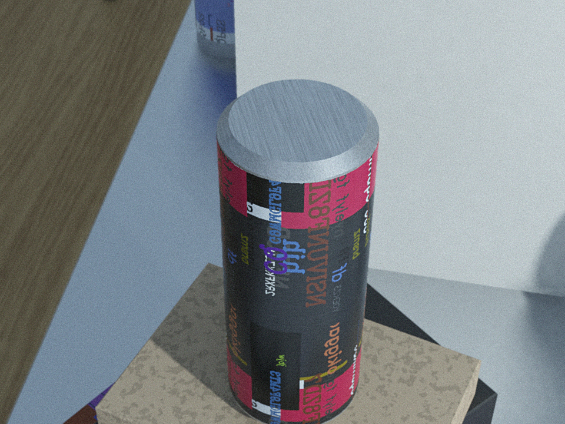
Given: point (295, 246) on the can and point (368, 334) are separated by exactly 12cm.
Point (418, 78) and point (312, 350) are 27.1cm apart.
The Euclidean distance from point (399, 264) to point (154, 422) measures 32.4cm.
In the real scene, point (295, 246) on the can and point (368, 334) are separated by 12cm, point to point.
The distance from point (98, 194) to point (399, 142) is 148.2cm.
